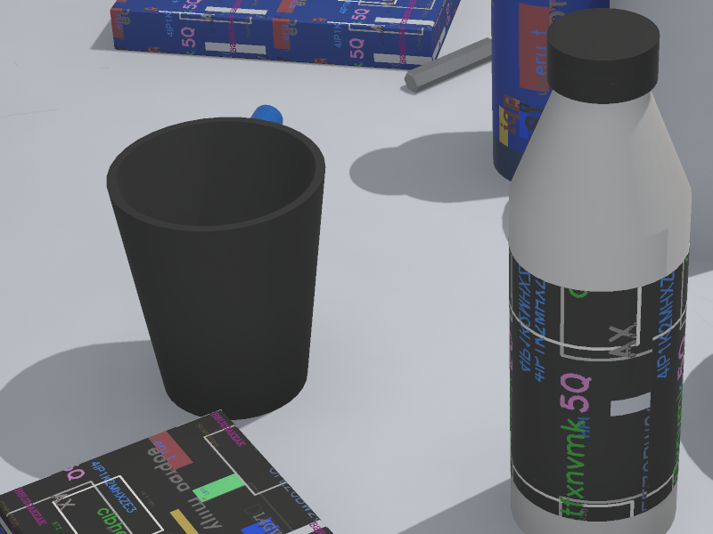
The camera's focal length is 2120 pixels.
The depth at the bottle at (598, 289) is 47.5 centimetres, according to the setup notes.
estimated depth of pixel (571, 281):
47.6 centimetres
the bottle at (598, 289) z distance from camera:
47.5 centimetres
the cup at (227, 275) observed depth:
53.8 centimetres
